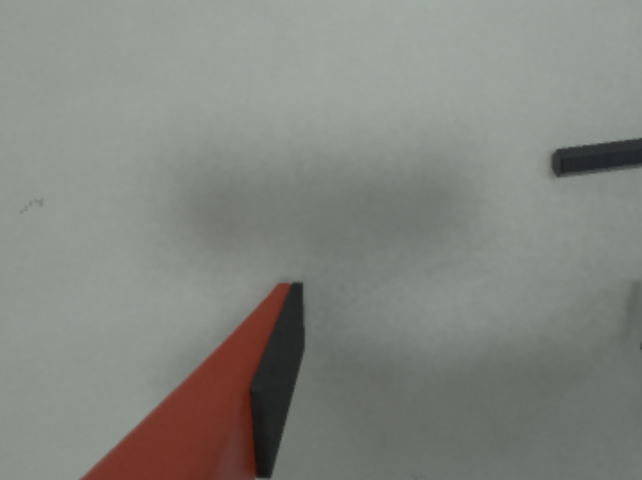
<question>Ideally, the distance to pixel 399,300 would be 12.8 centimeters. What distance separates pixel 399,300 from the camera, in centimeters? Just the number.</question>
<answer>10.9</answer>
